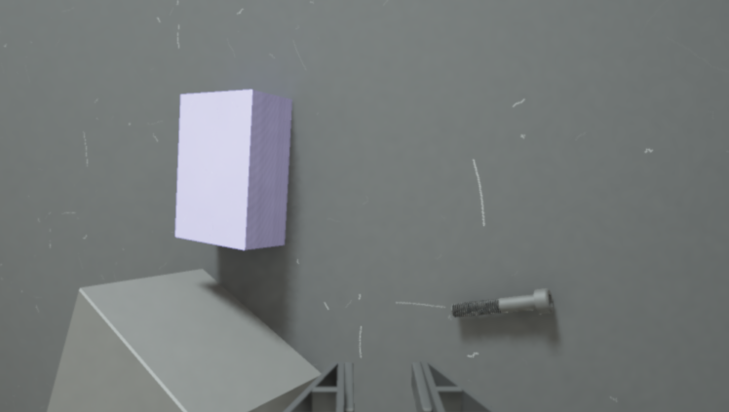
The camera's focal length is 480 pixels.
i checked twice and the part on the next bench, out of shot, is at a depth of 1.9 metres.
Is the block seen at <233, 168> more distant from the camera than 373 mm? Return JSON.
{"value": false}
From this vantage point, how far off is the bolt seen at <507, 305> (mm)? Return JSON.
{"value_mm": 194}
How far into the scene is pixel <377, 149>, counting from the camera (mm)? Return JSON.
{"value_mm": 233}
